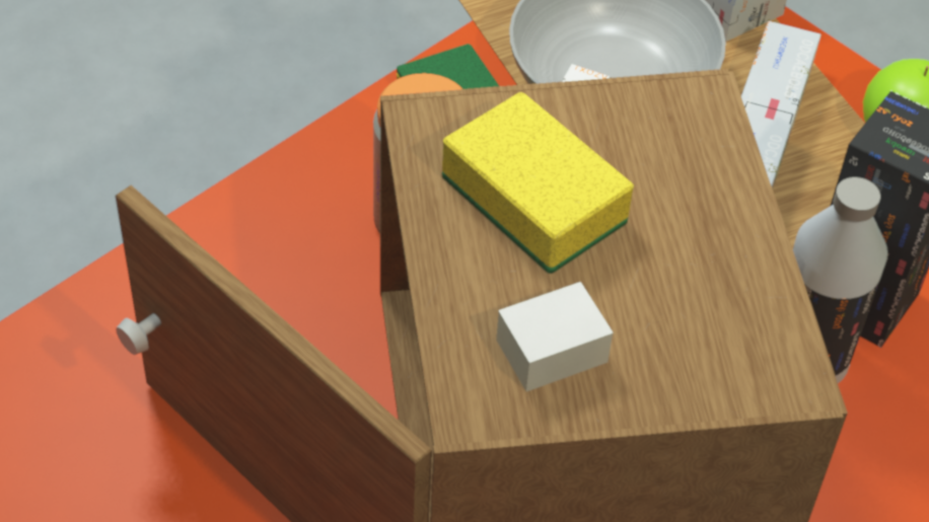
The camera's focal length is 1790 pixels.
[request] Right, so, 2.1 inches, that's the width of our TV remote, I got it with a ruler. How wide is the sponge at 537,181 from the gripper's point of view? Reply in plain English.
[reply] 3.2 inches
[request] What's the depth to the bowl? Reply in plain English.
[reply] Somewhere near 64 inches.
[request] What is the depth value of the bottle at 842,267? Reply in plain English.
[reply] Somewhere near 50 inches.
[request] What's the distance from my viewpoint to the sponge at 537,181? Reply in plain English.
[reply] It's about 45.9 inches away.
